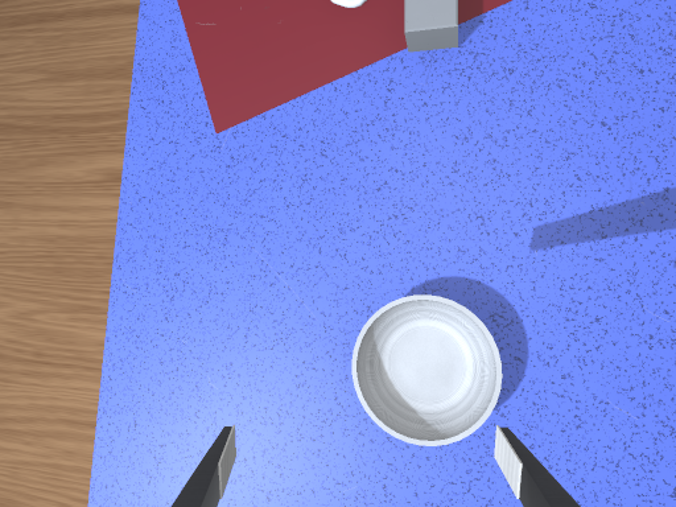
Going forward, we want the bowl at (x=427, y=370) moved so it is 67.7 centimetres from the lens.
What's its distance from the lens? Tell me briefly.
30 centimetres, roughly.

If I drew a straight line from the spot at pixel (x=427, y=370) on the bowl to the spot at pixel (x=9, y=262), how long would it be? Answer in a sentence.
The distance is about 130.2 centimetres.

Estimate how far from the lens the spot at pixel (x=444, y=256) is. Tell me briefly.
About 30.9 centimetres from the camera.

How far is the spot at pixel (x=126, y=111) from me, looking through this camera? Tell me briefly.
119 centimetres from the camera.

